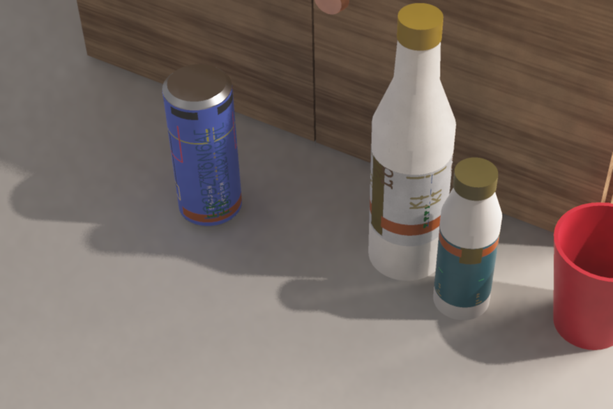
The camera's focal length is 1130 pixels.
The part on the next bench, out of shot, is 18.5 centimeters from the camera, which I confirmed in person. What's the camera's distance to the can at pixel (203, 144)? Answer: The camera is separated from the can at pixel (203, 144) by 86.6 centimeters.
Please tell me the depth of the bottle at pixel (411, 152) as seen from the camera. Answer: The range from the camera to the bottle at pixel (411, 152) is 79.4 centimeters.
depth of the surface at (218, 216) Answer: The camera is separated from the surface at (218, 216) by 92.4 centimeters.
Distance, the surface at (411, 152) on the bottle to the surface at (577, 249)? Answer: The Euclidean distance from the surface at (411, 152) on the bottle to the surface at (577, 249) measures 15.3 centimeters.
